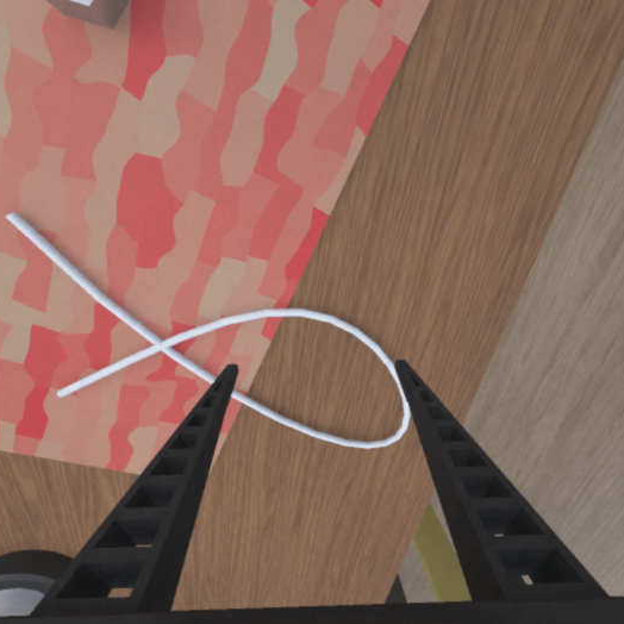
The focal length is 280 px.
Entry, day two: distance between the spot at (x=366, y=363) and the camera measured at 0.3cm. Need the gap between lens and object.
It looks closer to 24.9cm, so I'd double-check that 0.3cm.
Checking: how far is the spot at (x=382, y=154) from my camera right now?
Roughly 18.2cm.
